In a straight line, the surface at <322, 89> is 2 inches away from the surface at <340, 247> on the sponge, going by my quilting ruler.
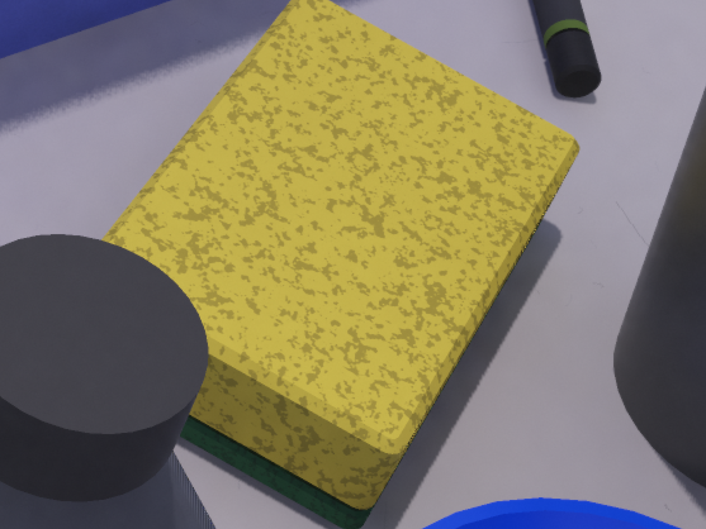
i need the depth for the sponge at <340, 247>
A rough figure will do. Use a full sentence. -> The sponge at <340, 247> is at a depth of 23 inches.
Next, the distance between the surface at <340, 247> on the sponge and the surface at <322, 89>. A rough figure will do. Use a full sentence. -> Measured point to point, the surface at <340, 247> on the sponge and the surface at <322, 89> are 2 inches apart.
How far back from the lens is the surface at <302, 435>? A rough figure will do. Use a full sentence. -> The depth of the surface at <302, 435> is 22 inches.
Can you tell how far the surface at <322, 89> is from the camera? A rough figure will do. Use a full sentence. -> The surface at <322, 89> is at a depth of 24 inches.
